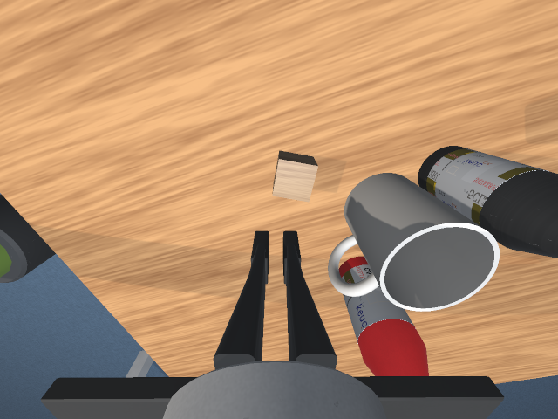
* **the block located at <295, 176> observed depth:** 18.6 cm
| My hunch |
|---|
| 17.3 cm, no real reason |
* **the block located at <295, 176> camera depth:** 18.6 cm
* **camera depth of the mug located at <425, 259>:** 19.6 cm
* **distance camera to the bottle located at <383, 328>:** 18.2 cm
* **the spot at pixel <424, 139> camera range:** 20.3 cm
